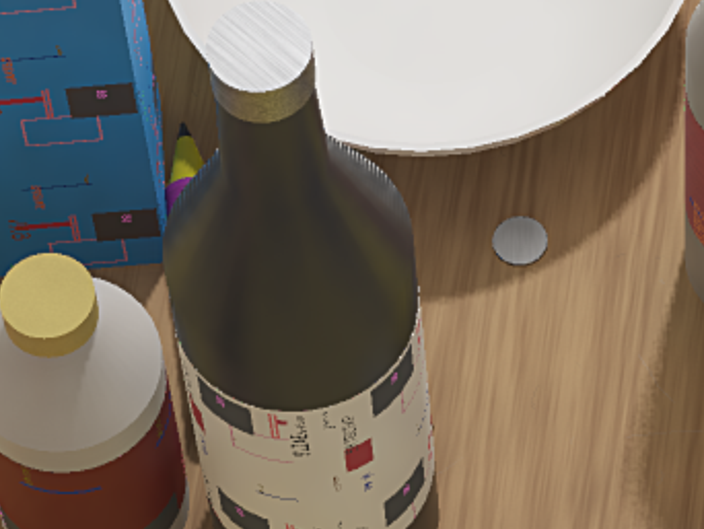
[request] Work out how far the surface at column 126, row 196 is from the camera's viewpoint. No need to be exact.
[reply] ~5 ft
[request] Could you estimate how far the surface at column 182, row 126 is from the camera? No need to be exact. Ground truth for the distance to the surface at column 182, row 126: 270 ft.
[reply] About 6 ft, going by the photo. Is 270 ft a typo?
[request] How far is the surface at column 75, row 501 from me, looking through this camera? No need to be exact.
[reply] ~5 ft
